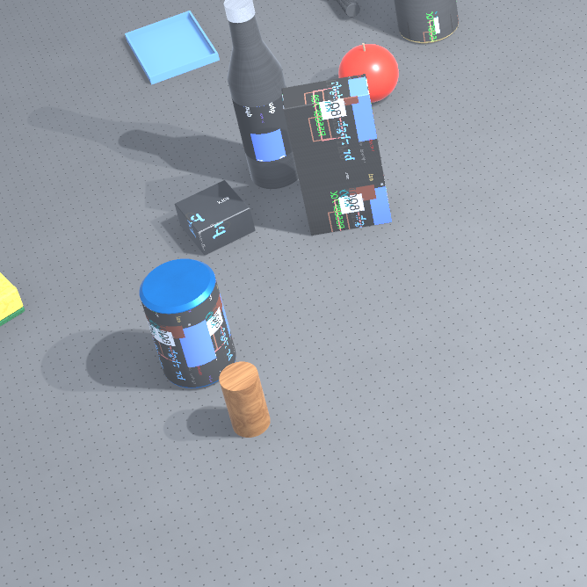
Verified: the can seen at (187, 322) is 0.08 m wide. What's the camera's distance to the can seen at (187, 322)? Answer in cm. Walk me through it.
Physical size ≈ 8.0 cm (given)
Endpoints: (152, 333), (224, 312)
Size in the image = √((224 - 152)² + (333 - 312)²) = 75 px
Focal length ≈ 1580 px
Distance from the camera = focal length · physical size / size in the image = 1580 · 8.0 / 75 = 168.5 cm
